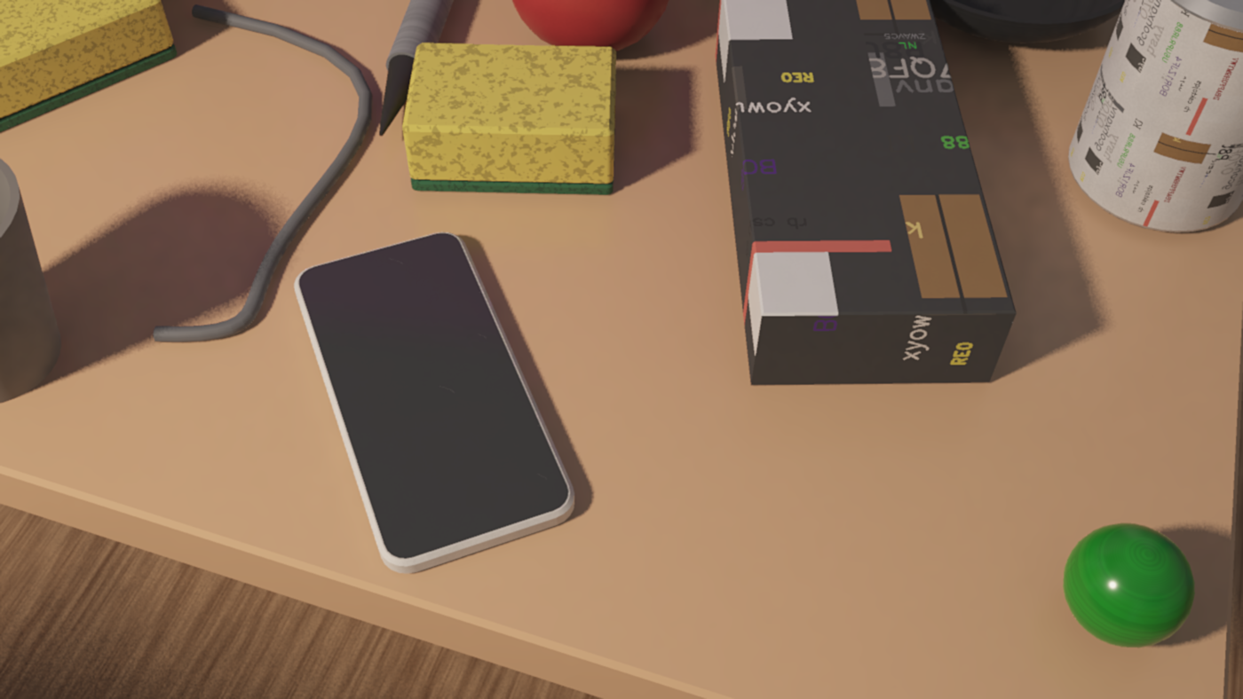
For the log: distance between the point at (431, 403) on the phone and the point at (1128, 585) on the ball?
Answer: About 24.4 centimeters.
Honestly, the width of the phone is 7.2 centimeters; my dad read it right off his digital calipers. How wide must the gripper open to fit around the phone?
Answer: 7.2 centimeters.
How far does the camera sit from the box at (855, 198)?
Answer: About 51.9 centimeters.
